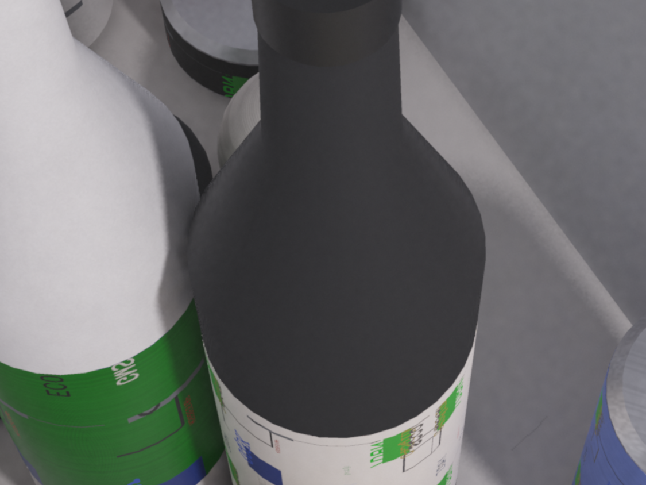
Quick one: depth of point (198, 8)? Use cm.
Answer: 63 cm.
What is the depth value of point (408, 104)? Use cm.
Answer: 64.7 cm.
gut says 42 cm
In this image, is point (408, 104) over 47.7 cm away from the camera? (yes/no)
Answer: Yes.
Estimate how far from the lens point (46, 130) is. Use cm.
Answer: 36.5 cm.
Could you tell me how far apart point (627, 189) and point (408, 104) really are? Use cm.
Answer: 13 cm.
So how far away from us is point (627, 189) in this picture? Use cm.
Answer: 54.4 cm.
